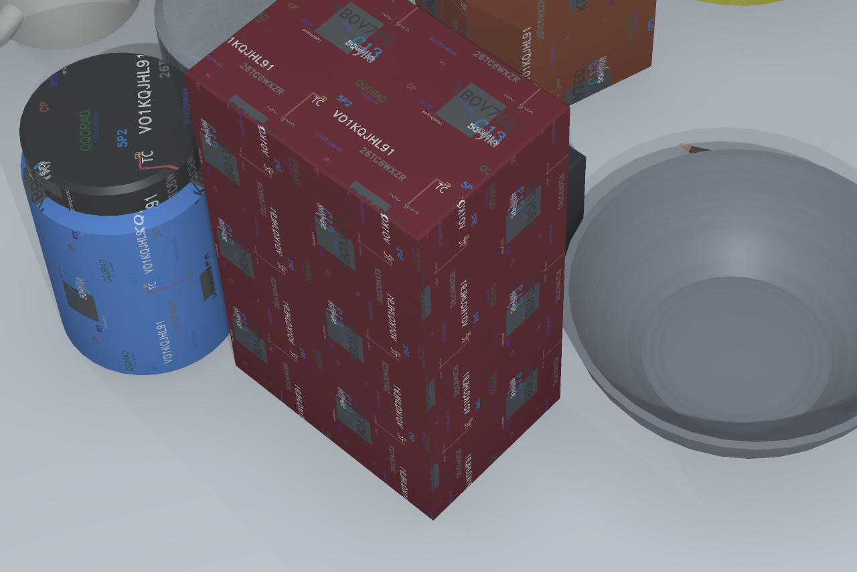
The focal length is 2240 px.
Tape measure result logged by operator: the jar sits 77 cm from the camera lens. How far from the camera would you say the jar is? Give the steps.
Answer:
Depth ≈ 77.0 cm (from the question)
So the depth is 77.0 cm.
